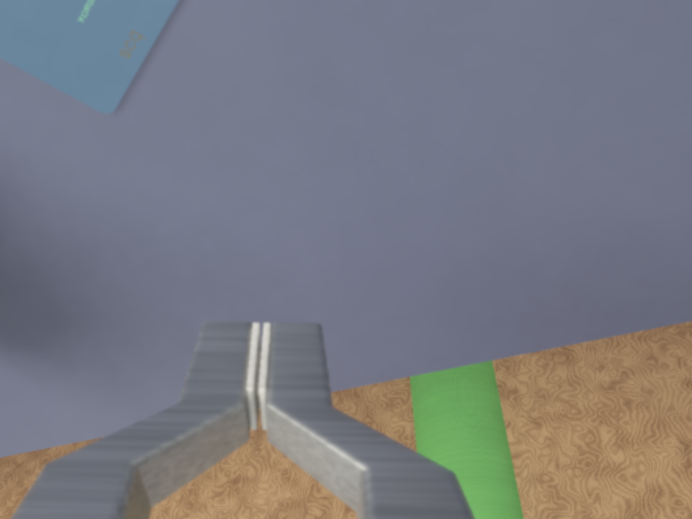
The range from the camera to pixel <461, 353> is 256mm.
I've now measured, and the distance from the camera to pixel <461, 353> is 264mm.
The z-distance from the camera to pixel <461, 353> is 264mm.
